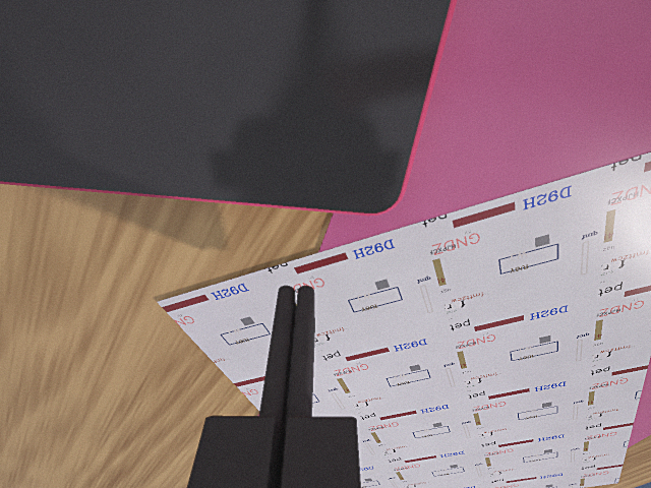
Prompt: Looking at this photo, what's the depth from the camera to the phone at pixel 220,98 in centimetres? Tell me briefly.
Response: 10.2 cm.

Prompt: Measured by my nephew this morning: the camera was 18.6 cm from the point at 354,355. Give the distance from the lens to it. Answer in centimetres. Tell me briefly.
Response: That's 18.6 cm.

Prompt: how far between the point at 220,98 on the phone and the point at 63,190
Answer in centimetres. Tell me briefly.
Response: I get 7.3 cm.

